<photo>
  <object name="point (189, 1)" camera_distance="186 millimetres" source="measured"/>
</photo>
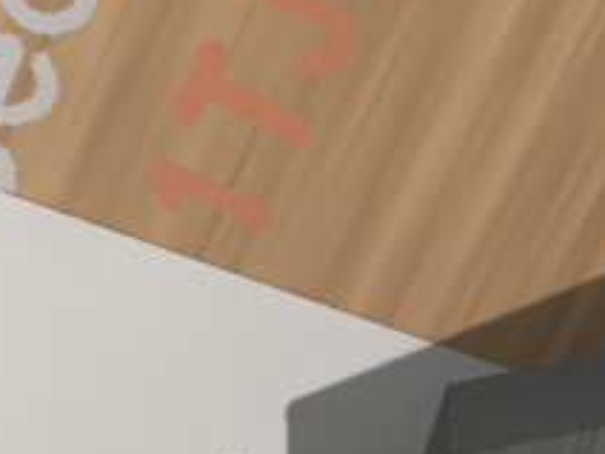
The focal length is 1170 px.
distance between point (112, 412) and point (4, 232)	35 millimetres
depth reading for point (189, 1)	186 millimetres
